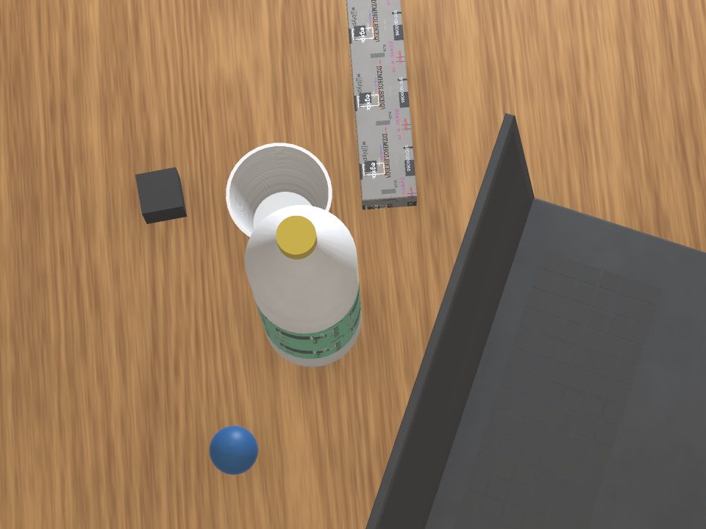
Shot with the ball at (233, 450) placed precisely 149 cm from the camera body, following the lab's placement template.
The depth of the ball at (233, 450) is 149 cm.
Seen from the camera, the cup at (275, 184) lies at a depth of 155 cm.
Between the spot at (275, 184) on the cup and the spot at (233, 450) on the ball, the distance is 22 cm.
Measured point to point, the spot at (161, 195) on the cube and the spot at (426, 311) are 23 cm apart.
